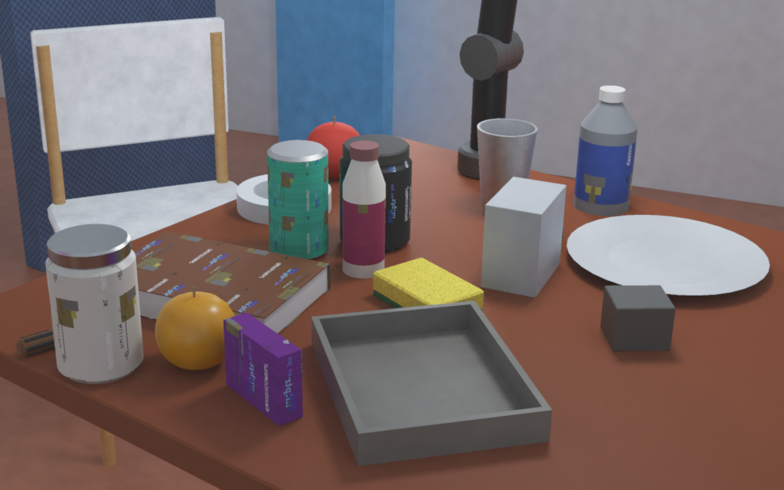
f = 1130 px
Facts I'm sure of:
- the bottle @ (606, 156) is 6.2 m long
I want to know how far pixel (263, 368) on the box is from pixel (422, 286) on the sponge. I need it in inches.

It's about 9.6 in.

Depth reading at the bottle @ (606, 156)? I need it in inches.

I'd say 53.3 in.

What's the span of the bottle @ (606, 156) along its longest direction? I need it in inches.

About 6.2 in, going by the photo. Is 6.2 m a typo?

